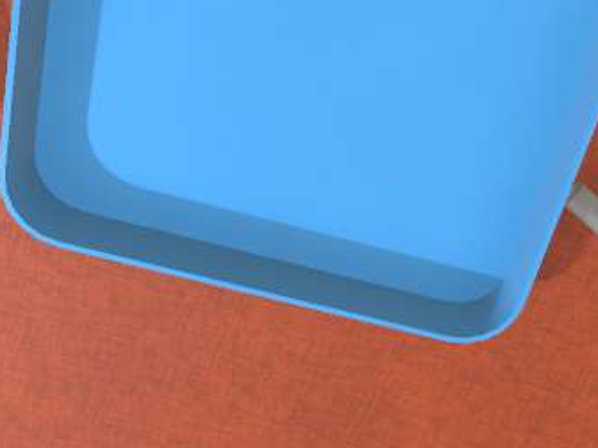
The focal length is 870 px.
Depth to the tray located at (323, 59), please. 0.422m
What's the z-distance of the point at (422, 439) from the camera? 0.51m
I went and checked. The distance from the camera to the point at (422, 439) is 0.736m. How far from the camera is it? 0.736m
